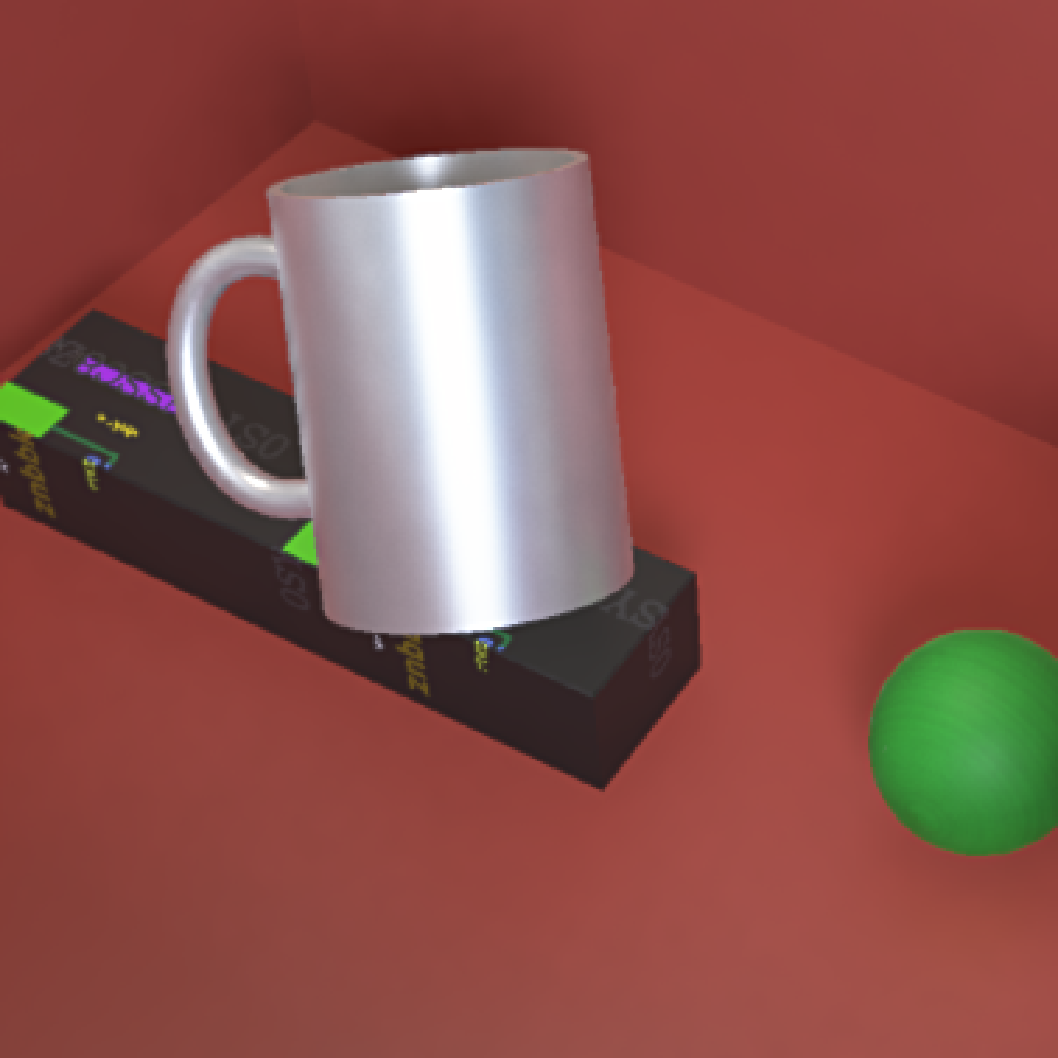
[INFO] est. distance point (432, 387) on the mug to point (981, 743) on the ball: 16 cm
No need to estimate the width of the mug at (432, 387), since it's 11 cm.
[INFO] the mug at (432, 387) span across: 11 cm
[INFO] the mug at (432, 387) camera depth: 61 cm
